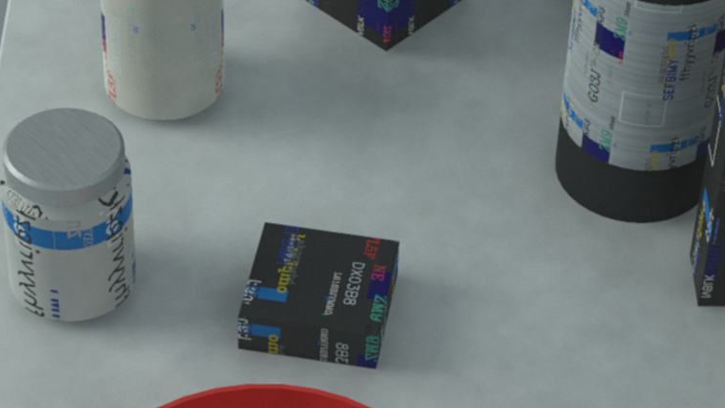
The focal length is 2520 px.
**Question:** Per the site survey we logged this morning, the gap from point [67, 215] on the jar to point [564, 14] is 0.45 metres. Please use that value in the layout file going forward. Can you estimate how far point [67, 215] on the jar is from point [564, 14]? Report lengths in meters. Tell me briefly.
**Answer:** That's given as 0.45 metres.

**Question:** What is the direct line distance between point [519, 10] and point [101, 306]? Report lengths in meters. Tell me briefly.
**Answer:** Straight line: 0.41 metres.

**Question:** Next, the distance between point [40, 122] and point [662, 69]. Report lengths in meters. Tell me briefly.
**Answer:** 0.37 metres

